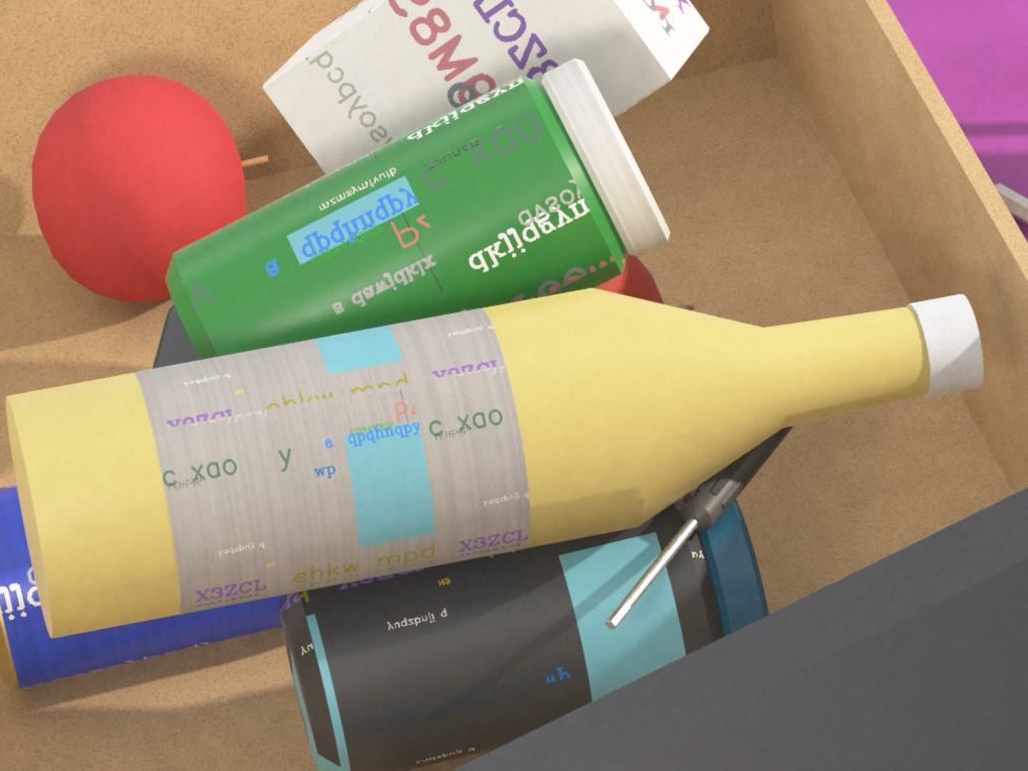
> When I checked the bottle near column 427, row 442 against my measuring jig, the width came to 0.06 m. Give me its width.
0.06 m
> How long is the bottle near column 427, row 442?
0.24 m
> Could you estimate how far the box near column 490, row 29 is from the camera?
1.5 m
